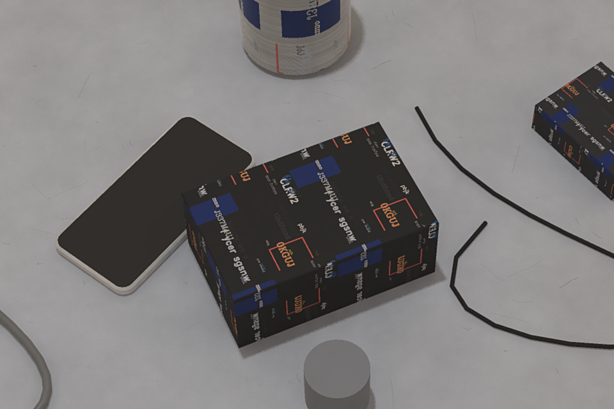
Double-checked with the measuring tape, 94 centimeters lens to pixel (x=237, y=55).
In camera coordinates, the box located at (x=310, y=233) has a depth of 80.9 centimeters.
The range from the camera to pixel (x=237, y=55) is 94 centimeters.
